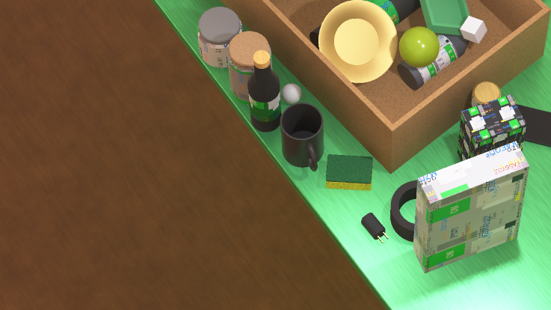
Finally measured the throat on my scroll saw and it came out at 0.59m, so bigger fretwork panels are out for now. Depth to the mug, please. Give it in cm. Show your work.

Physical span ≈ 12.5 cm
Opposite edges: (302, 102), (302, 167)
Span in pixels = 167 - 102 = 65 px
Focal length ≈ 1930 px
Depth = focal length · physical span / span in pixels = 1930 · 12.5 / 65 = 371.2 cm
